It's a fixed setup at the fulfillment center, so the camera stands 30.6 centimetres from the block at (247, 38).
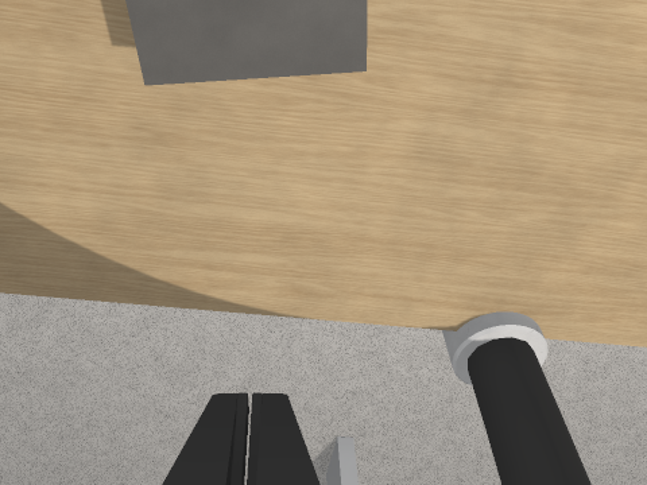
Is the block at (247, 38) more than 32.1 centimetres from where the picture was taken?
No

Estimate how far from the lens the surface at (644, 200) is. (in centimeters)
44.7 centimetres

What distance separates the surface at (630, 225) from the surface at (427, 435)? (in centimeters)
164.2 centimetres

